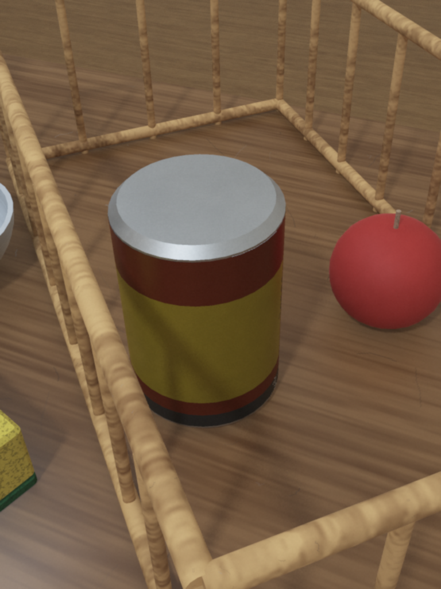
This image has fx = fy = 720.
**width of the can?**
2.8 in

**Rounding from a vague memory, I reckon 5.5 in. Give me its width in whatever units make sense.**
2.8 in

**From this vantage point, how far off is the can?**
11.1 in

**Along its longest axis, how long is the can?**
4.9 in

